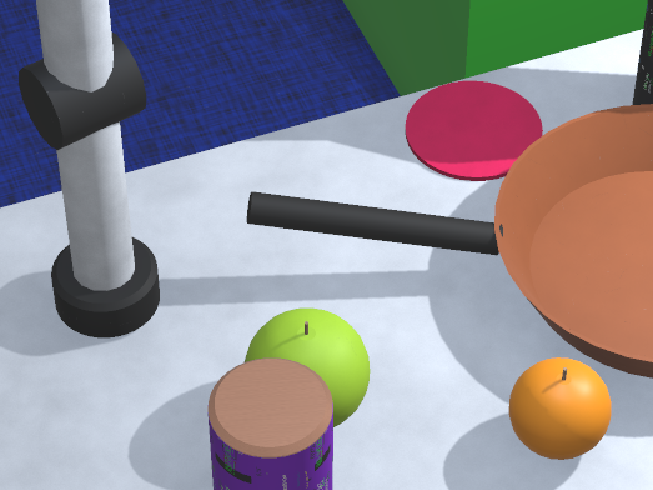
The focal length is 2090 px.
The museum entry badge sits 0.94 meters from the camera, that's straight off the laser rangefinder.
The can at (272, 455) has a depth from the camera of 1.21 meters.
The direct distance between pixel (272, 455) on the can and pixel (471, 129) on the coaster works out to 0.41 meters.
